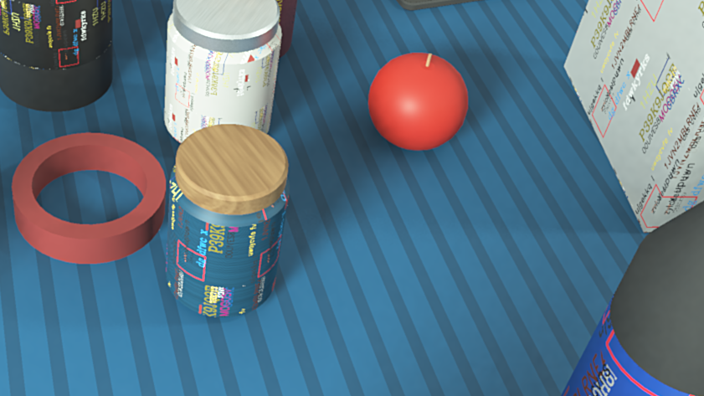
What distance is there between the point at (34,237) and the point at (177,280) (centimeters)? 10.3
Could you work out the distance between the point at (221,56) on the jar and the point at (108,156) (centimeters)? 11
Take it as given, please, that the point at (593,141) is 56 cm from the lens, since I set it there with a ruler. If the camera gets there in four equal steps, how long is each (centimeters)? 14
